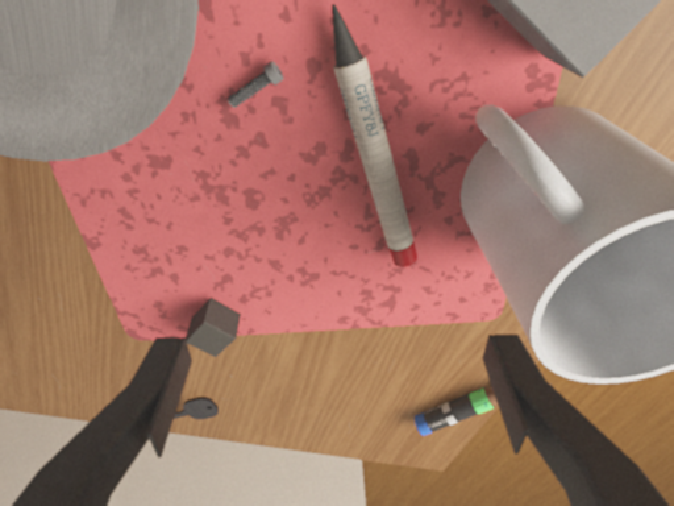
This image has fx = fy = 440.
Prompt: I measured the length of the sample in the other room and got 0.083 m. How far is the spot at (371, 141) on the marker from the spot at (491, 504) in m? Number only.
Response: 2.398

